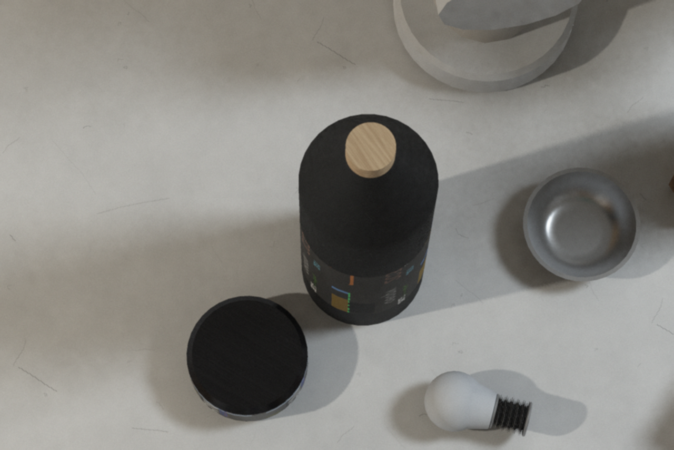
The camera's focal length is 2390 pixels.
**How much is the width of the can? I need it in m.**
Probably around 0.08 m.

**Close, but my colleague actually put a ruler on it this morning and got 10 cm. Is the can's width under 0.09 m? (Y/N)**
N

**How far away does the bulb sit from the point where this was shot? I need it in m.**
1.96 m.

